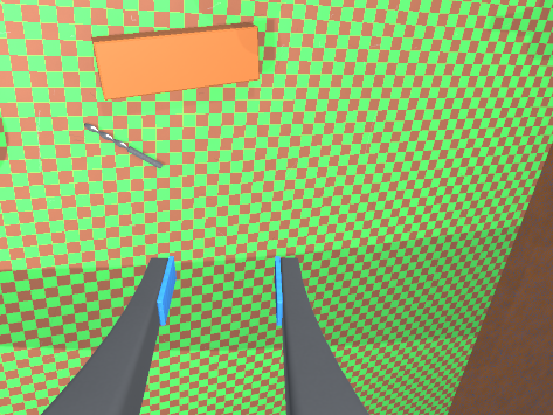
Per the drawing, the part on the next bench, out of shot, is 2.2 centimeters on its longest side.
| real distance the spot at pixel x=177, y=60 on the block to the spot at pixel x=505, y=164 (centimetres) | 43.5 |
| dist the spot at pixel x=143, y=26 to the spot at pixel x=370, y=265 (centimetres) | 38.2 |
